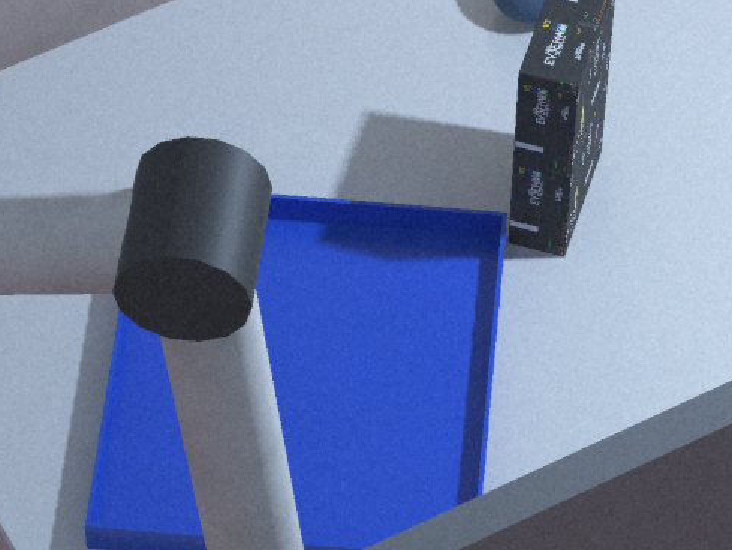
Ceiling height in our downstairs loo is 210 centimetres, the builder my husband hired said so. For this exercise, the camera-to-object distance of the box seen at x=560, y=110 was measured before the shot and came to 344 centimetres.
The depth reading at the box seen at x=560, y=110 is 344 centimetres.
